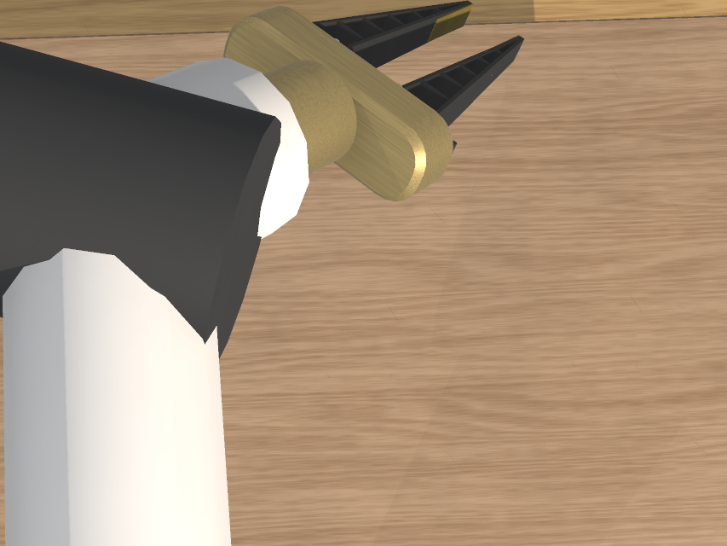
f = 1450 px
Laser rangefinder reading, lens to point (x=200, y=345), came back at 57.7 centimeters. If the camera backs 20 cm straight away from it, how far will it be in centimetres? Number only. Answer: 77.7
